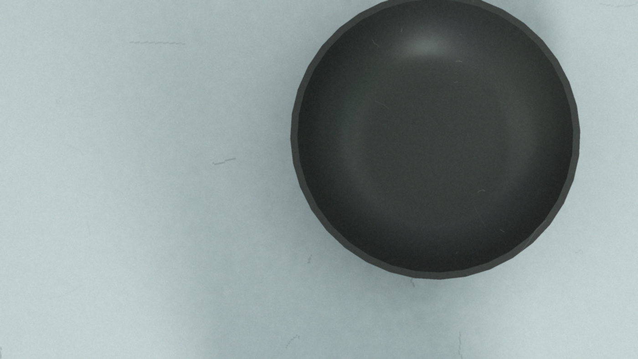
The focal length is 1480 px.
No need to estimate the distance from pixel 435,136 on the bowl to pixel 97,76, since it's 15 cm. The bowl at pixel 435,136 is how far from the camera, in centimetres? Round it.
64 cm
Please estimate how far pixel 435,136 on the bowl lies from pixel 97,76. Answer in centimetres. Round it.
15 cm
